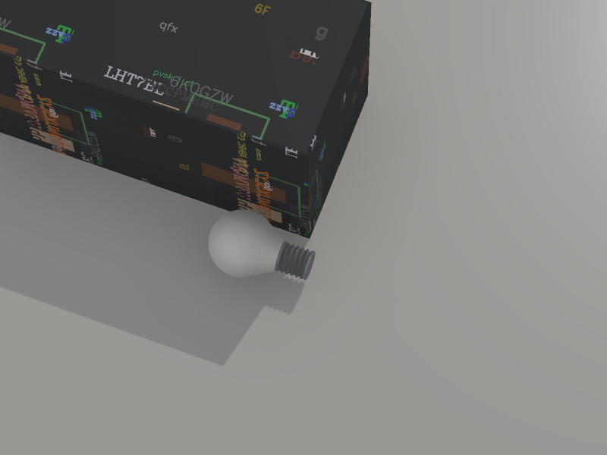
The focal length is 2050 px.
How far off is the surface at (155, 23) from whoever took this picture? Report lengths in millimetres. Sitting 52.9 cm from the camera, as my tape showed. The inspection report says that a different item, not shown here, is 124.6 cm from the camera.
529 millimeters
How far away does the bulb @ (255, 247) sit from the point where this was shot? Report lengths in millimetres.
548 millimeters
